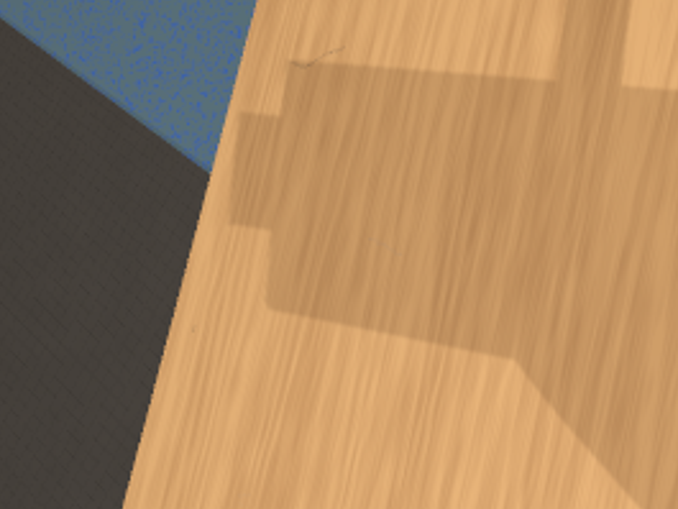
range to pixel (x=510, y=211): 253 mm
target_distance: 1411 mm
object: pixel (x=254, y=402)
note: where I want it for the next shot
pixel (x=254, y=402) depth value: 289 mm
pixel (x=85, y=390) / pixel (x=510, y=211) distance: 1462 mm
